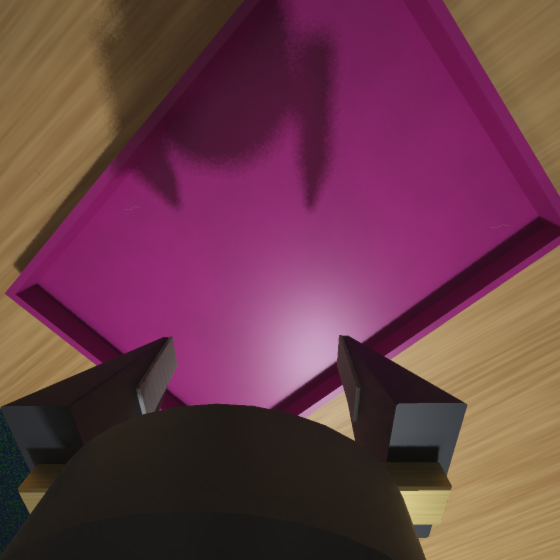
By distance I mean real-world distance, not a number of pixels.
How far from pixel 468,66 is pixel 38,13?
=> 20cm.
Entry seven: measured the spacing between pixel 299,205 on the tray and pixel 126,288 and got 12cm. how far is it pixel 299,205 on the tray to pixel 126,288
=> 12cm.
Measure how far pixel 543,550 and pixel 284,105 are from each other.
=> 42cm.
